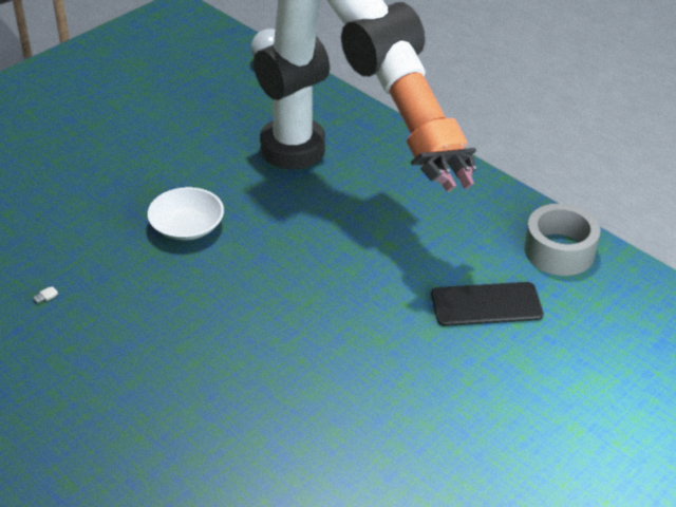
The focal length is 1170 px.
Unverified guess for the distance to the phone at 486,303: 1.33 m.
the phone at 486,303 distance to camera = 1.62 m
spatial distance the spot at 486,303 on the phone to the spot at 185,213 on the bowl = 0.47 m
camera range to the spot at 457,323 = 1.59 m
